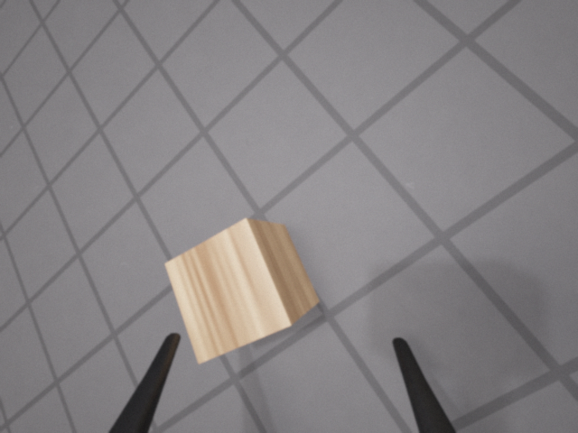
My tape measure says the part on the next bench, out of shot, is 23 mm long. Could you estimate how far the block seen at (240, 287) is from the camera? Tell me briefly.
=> The block seen at (240, 287) sits 98 mm from the camera.
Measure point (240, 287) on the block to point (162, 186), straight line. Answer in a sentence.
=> From point (240, 287) on the block to point (162, 186) it is 95 mm.
